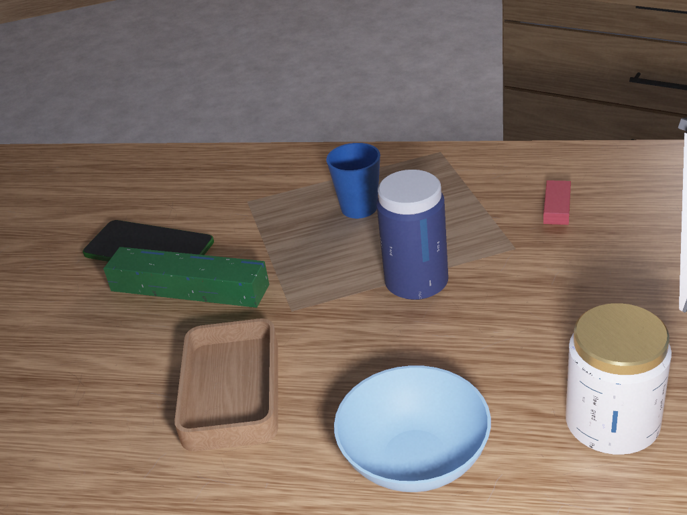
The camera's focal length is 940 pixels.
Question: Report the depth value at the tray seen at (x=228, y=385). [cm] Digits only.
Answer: 98.3

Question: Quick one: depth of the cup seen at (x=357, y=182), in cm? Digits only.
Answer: 115.8

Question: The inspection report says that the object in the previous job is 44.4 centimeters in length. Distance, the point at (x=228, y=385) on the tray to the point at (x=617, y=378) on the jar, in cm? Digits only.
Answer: 39.9

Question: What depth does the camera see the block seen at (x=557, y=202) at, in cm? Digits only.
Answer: 115.2

